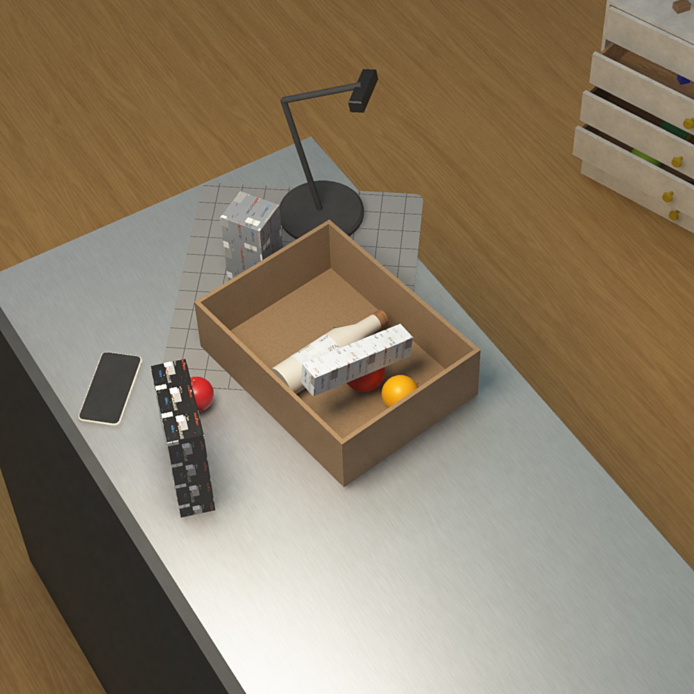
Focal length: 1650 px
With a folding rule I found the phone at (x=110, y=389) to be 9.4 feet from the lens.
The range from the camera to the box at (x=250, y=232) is 9.4 feet.
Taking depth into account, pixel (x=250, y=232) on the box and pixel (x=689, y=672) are 3.4 feet apart.
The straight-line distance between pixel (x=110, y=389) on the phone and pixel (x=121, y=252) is 1.1 feet.
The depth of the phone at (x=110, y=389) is 9.4 feet.
